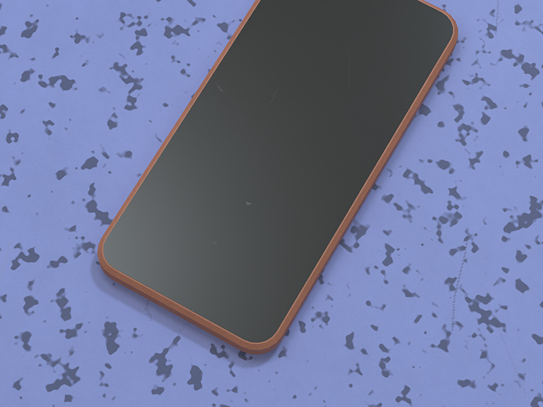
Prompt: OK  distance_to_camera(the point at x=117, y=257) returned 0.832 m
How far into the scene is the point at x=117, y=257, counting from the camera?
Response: 0.832 m.

